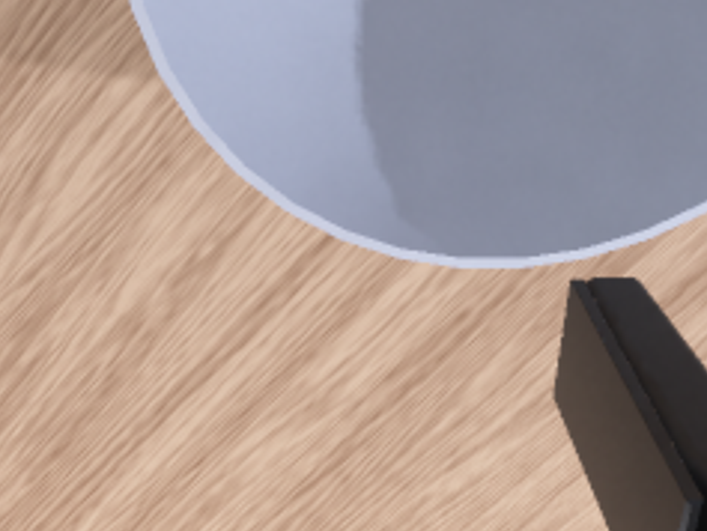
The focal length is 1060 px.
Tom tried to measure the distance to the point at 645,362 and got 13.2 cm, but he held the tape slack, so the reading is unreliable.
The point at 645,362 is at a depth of 10.6 cm.
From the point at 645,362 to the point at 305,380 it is 28.9 cm.
